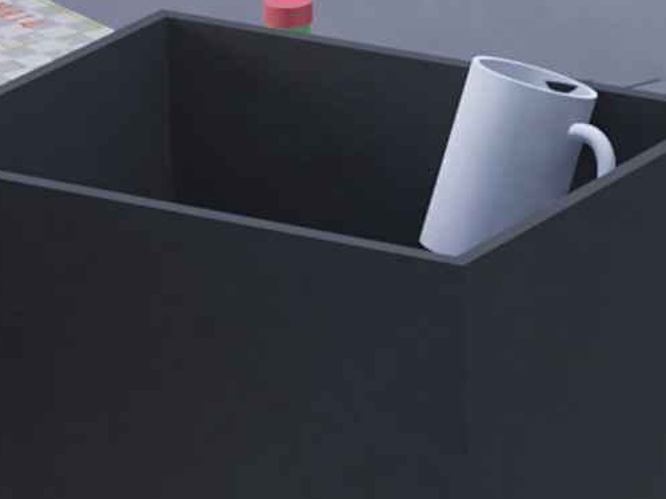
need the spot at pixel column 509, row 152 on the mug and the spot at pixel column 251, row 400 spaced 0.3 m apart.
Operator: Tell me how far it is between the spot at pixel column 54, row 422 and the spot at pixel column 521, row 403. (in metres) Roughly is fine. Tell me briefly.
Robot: ~0.3 m
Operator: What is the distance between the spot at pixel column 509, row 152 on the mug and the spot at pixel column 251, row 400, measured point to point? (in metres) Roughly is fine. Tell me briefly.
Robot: About 0.2 m.
